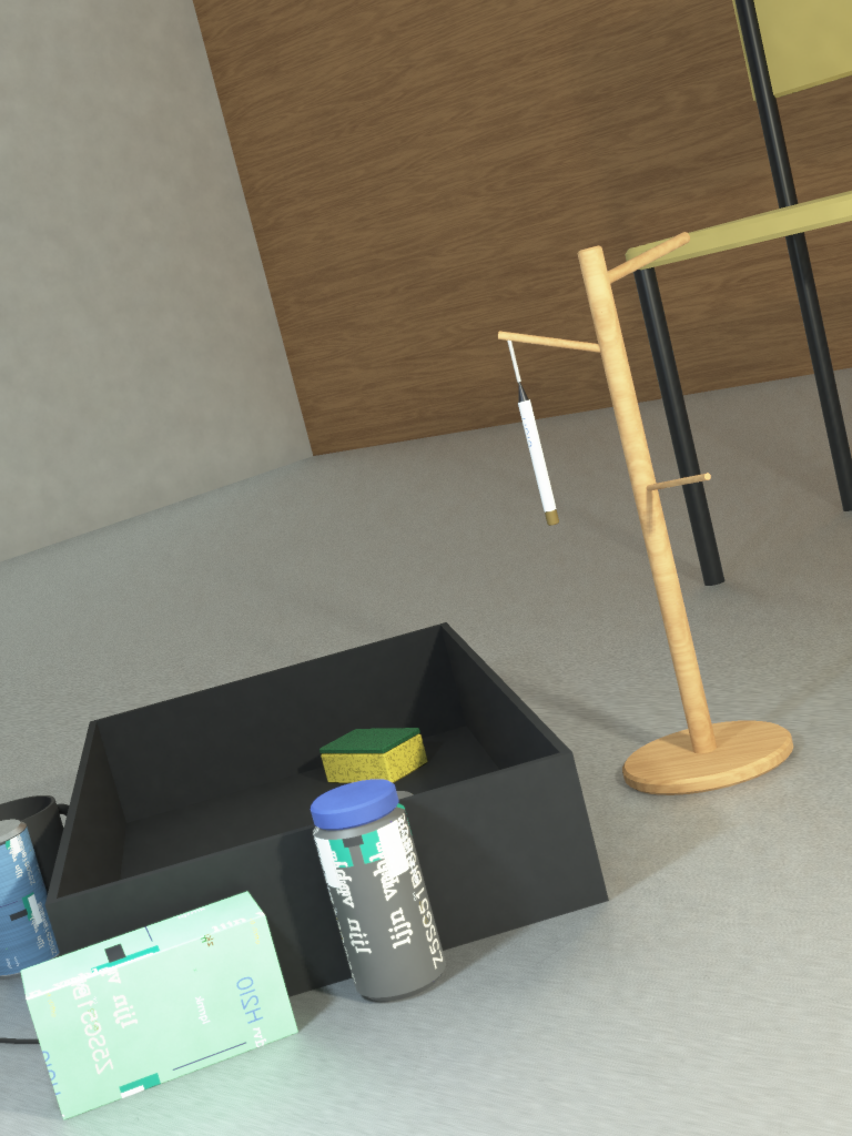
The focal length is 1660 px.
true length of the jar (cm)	15.5
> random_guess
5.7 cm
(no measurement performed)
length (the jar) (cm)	15.5
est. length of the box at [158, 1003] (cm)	16.7
